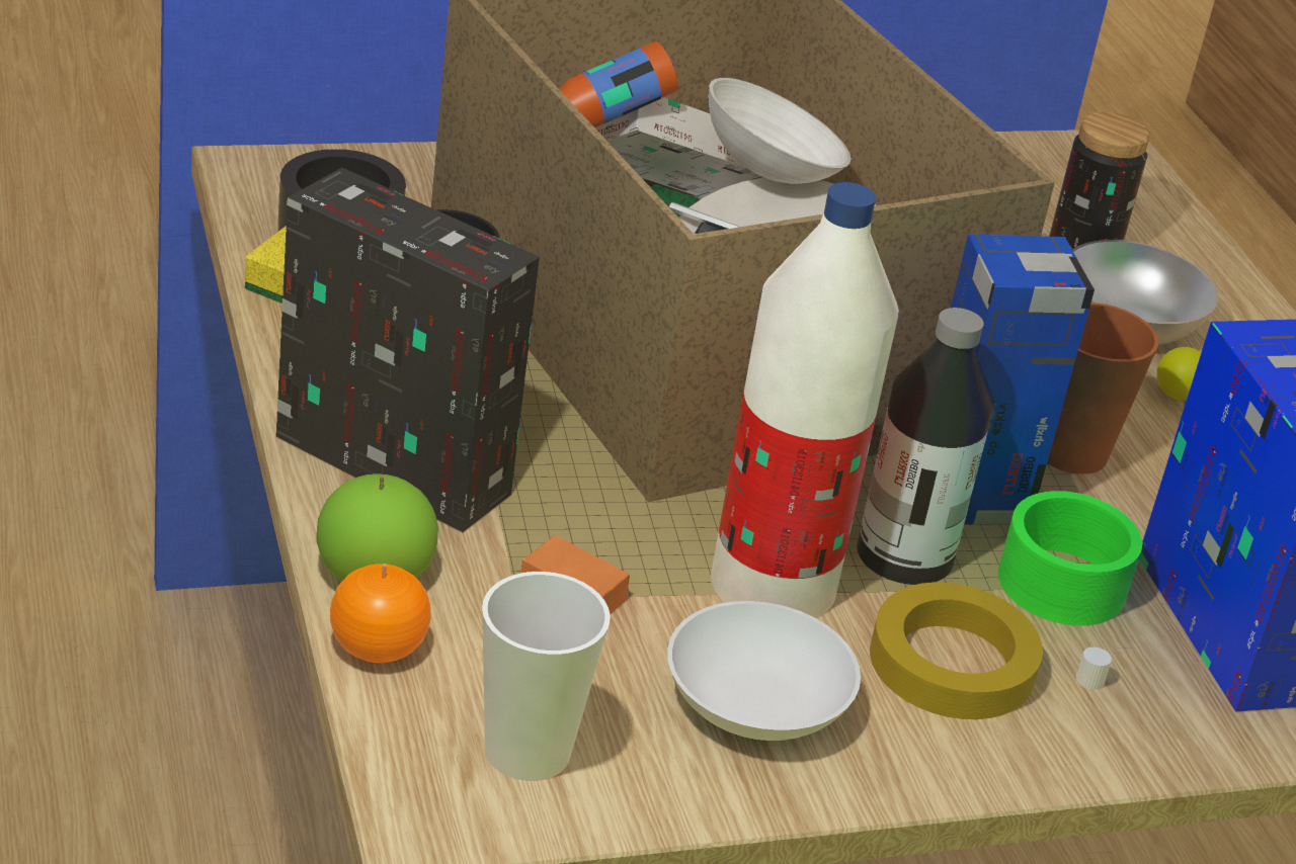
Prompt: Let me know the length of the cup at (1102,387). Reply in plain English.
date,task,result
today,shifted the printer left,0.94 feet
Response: Roughly 0.4 feet.

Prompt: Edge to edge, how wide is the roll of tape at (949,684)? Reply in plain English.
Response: Roughly 0.4 feet.

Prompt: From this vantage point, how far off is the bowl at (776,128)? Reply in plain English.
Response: About 6.3 feet.

